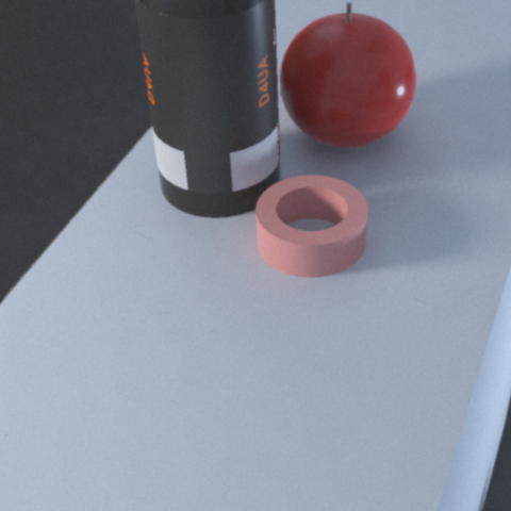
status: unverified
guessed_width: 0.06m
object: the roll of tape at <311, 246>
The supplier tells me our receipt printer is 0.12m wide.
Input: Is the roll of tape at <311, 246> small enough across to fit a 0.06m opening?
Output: yep
